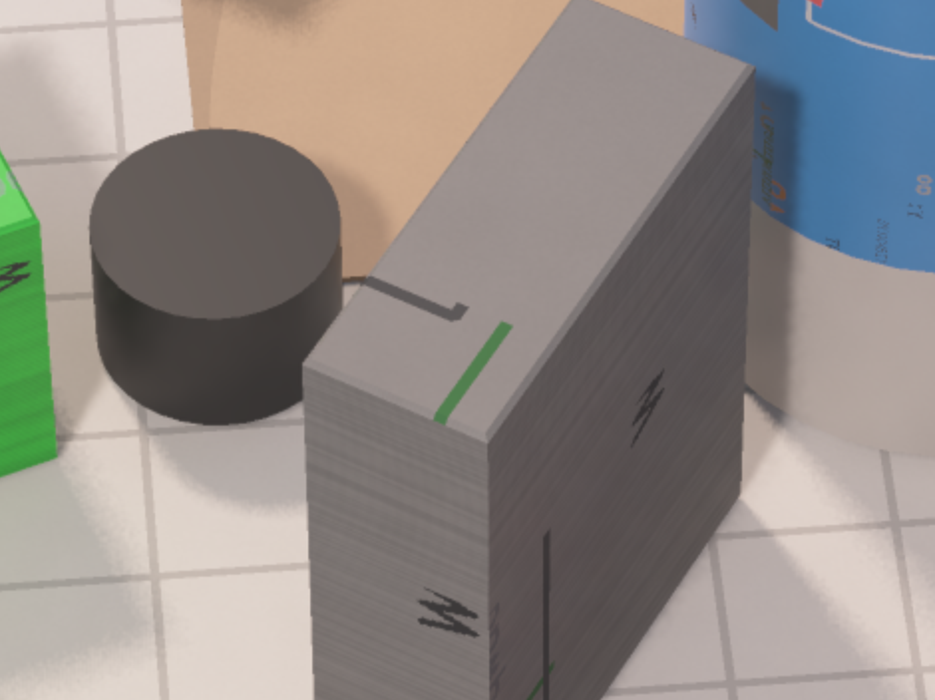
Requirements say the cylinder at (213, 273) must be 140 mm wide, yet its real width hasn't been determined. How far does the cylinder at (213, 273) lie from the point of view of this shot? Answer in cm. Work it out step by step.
Actual size ≈ 3.5 cm
Opposite edges: (93, 280), (341, 273)
Size in the image = √((341 − 93)² + (280 − 273)²) = 248 px
Focal length ≈ 7960 px
Depth = focal length × actual size / size in the image = 7960 × 3.5 / 248 = 112.3 cm
